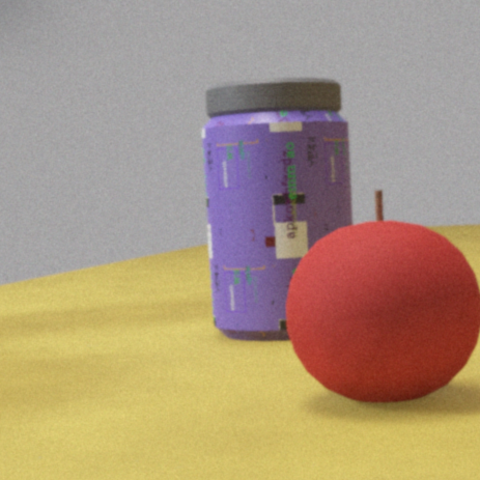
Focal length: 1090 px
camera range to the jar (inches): 20
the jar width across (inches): 3
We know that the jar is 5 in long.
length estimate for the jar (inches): 5
